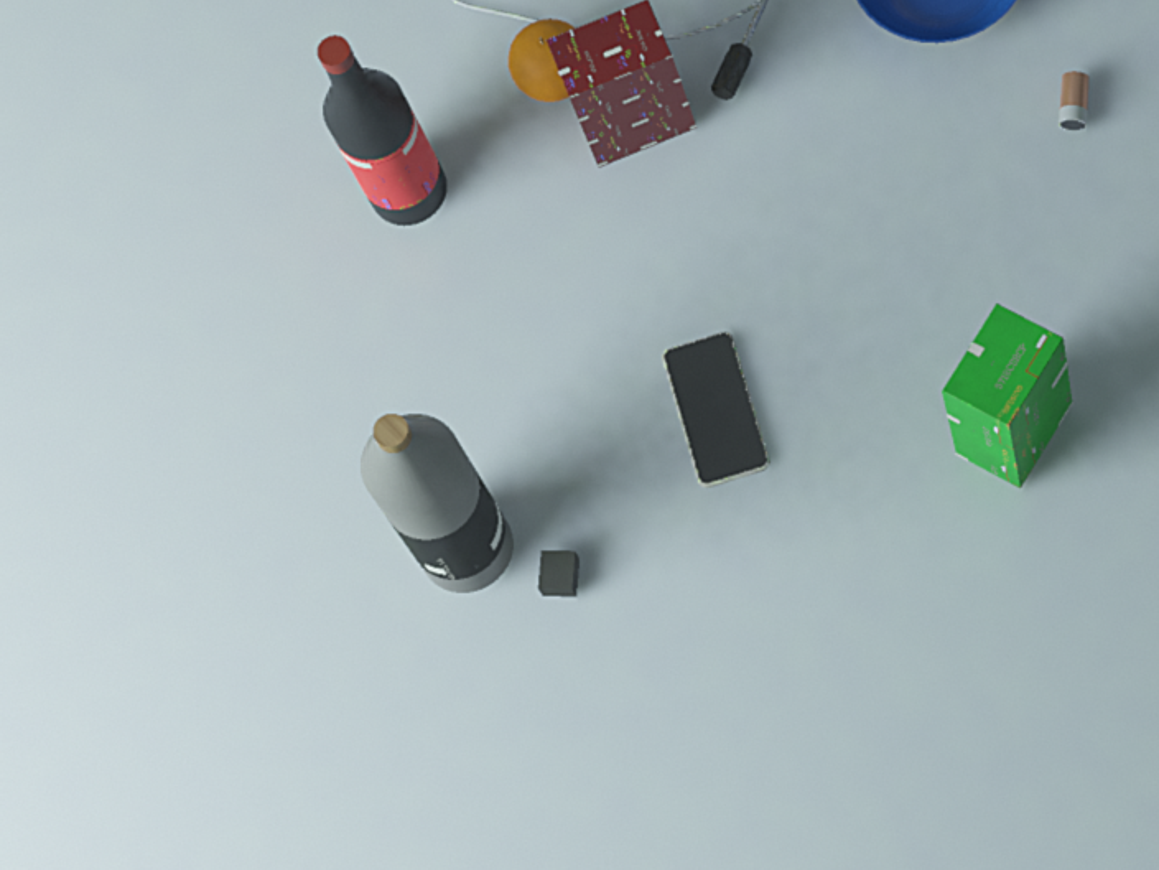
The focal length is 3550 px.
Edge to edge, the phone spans 7 centimeters.
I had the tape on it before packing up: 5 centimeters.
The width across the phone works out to 5 centimeters.
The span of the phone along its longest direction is 10 centimeters.
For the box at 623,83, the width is 7 centimeters.
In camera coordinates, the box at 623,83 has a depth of 239 centimeters.
